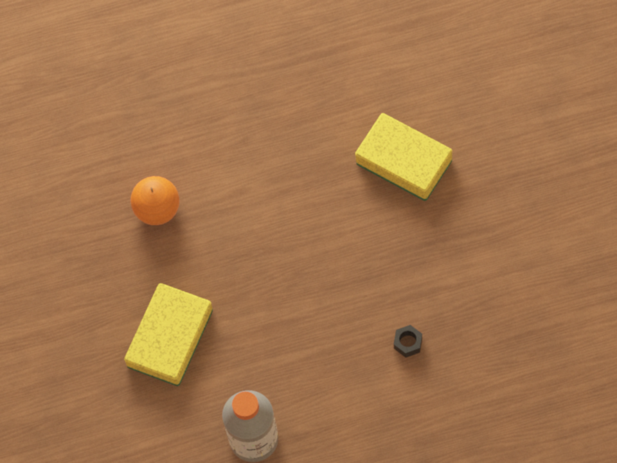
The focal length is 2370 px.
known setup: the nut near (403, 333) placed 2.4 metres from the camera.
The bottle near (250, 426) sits 2.3 metres from the camera.
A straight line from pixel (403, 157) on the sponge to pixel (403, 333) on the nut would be 0.2 metres long.
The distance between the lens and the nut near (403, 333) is 2.4 metres.
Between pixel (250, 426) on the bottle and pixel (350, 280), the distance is 0.2 metres.
